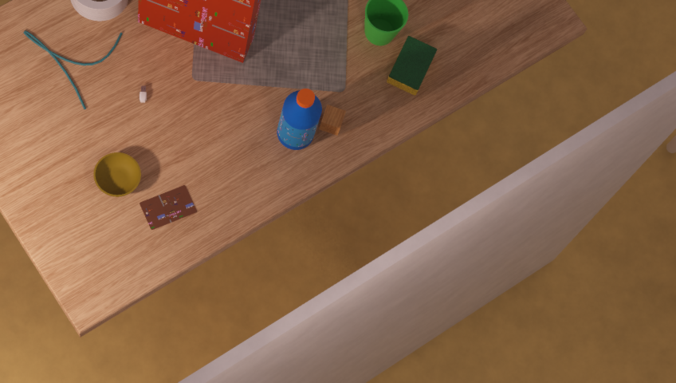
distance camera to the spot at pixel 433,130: 3.62 m
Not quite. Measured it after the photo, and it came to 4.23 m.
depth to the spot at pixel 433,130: 4.23 m
